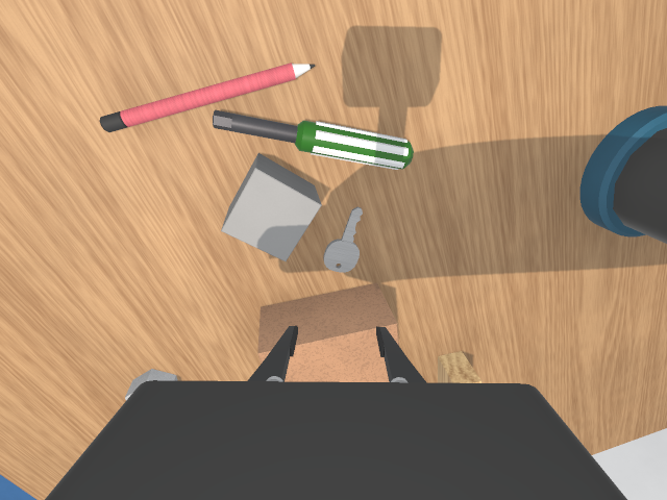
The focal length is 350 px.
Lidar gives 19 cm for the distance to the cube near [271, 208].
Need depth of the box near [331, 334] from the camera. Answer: 23 cm.
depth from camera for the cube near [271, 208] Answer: 19 cm.
